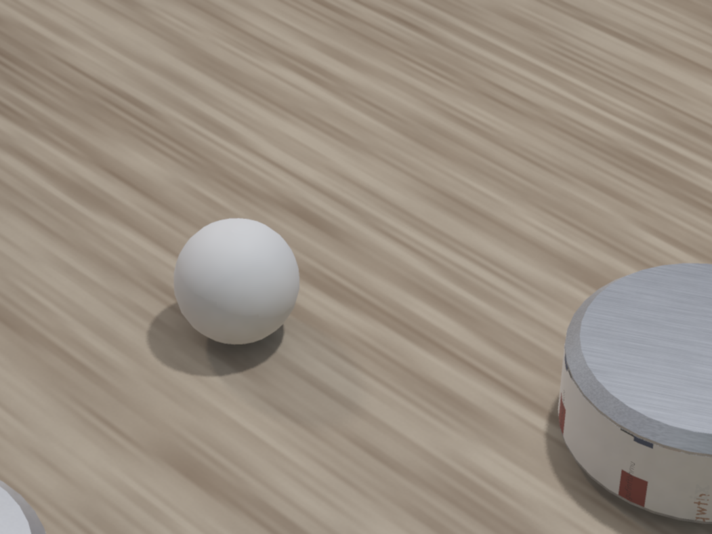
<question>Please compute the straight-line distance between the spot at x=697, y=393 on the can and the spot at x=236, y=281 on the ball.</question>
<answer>14.3 centimeters</answer>
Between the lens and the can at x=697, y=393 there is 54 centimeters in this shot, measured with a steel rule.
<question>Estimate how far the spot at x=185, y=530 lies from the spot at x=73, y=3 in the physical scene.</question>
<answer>30 centimeters</answer>
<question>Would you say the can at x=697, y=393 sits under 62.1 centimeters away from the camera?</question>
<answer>yes</answer>
